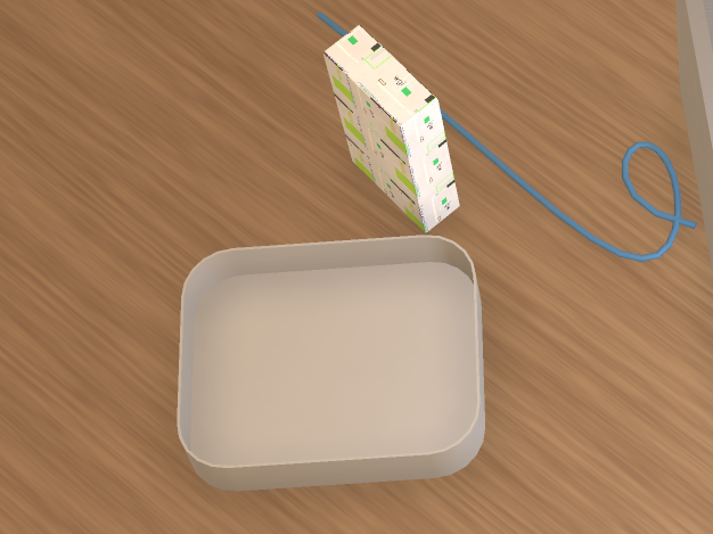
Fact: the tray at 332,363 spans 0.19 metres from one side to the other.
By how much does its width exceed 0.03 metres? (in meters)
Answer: 0.16 metres
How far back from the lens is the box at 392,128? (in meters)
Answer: 1.56 metres
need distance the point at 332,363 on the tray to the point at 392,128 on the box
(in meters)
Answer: 0.16 metres
